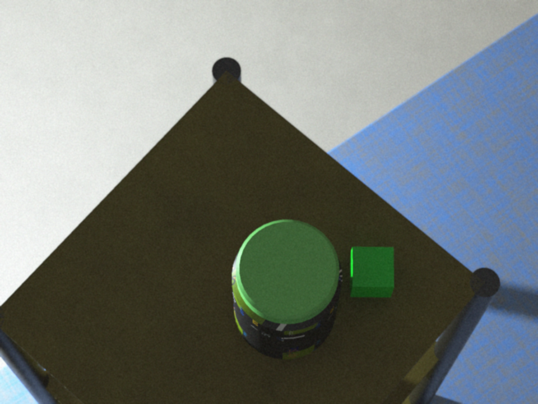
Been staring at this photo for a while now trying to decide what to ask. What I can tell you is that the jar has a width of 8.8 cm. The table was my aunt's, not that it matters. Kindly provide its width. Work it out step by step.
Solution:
Actual size ≈ 8.8 cm (given)
There's nothing to calculate: the width is 8.8 cm.
